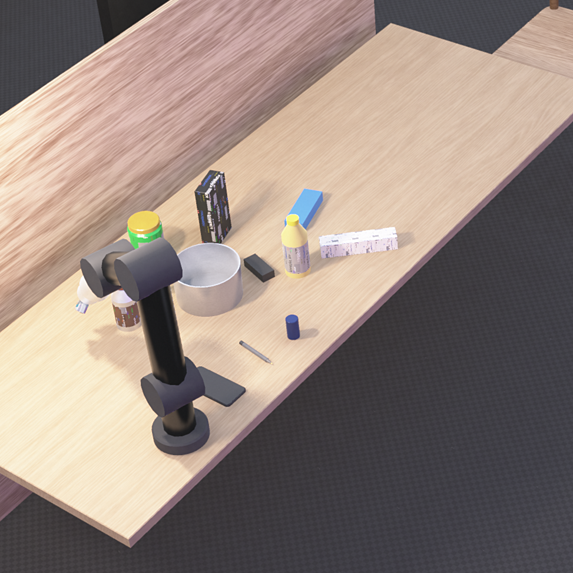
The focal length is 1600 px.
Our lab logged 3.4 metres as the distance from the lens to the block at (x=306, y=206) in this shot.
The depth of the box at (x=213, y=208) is 3.29 metres.
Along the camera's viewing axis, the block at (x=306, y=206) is 3.4 metres out.
